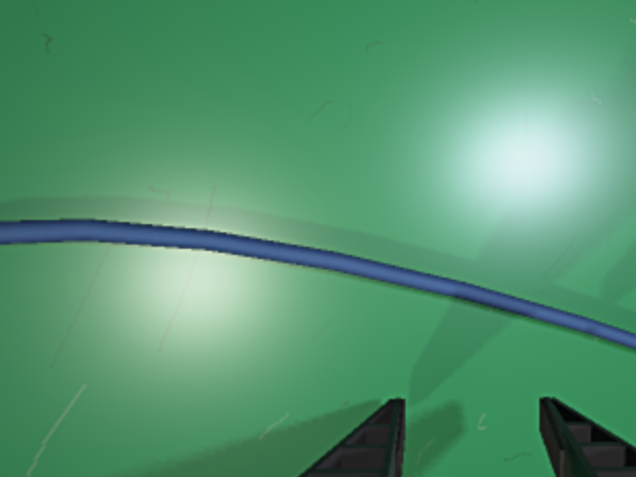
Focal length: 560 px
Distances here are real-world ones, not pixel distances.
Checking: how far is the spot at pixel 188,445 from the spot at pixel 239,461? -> About 1.3 cm
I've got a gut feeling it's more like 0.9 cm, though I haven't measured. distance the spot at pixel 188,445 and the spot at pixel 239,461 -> About 1.3 cm
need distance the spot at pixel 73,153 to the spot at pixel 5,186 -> About 1.5 cm
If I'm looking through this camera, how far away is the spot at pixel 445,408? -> About 16.1 cm
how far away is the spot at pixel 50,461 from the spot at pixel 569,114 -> About 16.9 cm
